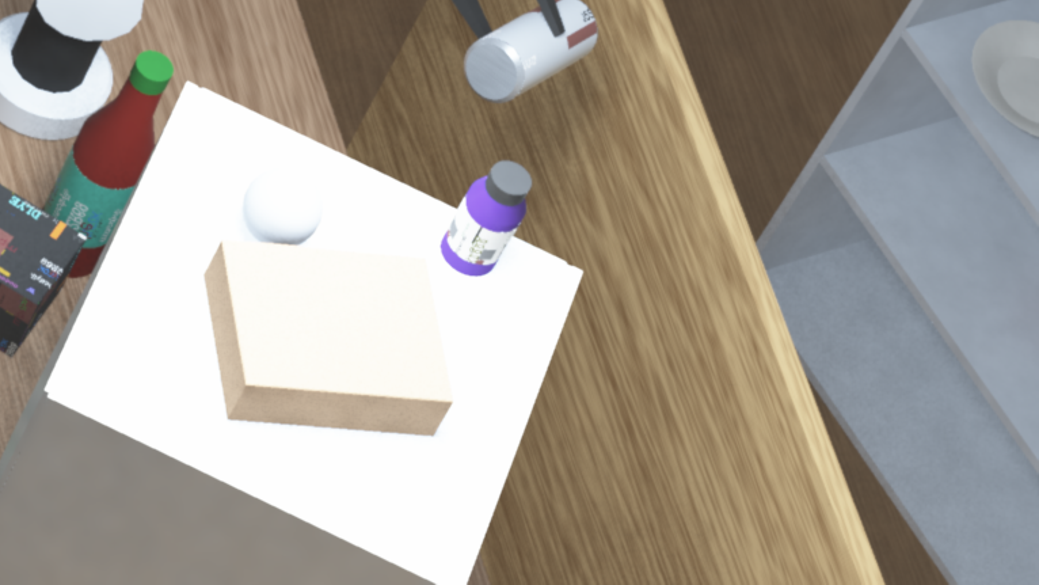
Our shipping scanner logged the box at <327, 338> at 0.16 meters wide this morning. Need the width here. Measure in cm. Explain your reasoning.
Real span = 16.0 cm (from the question)
Answer: 16.0 cm
